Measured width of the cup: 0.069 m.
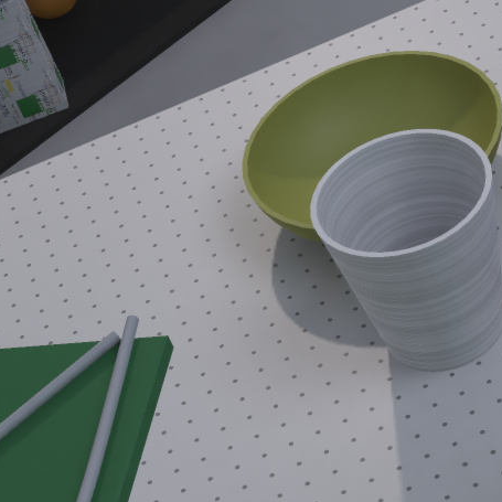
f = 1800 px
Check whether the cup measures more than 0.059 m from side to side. yes
